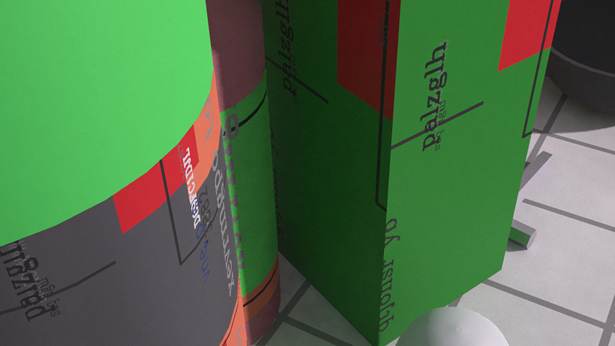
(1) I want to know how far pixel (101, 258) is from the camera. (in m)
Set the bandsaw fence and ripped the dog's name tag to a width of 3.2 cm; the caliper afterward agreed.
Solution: It's 0.105 meters away.
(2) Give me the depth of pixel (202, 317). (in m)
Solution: 0.135 meters.
